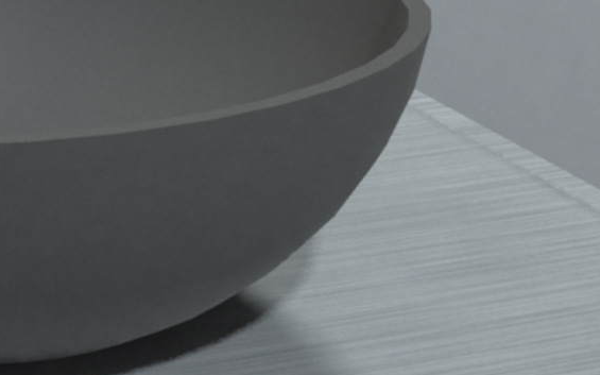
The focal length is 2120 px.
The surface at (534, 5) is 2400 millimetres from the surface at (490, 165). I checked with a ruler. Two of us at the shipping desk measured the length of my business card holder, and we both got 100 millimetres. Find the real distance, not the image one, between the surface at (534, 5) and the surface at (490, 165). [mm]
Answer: 2400 millimetres
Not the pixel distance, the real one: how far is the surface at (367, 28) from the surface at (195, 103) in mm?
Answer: about 37 millimetres
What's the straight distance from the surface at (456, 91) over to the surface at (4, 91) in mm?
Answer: about 2482 millimetres
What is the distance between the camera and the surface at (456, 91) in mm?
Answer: about 2805 millimetres
